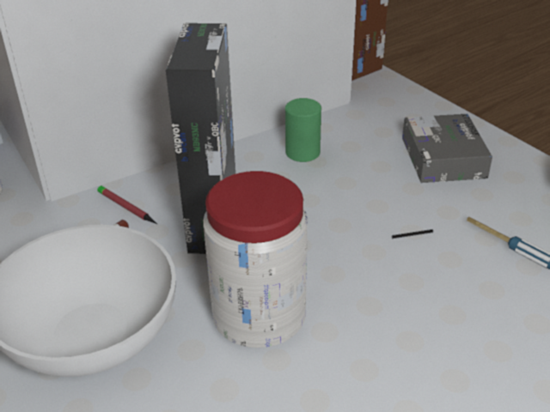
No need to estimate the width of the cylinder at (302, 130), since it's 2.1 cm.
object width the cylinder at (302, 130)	2.1 cm
